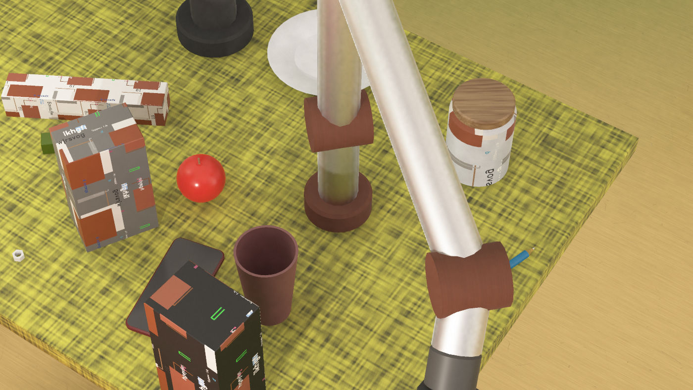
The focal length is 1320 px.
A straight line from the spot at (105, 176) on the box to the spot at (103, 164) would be 0.02 m long.
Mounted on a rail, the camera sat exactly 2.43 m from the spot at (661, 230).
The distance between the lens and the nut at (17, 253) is 1.62 m.
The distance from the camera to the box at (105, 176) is 1.54 m.
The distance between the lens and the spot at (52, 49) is 1.85 m.
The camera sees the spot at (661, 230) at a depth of 2.43 m.
